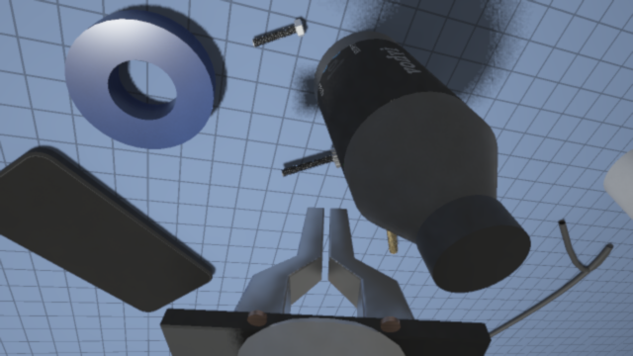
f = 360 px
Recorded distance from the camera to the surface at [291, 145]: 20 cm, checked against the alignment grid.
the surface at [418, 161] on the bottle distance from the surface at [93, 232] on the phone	19.3 cm.
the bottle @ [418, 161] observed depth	9.9 cm.
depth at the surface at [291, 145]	20 cm.
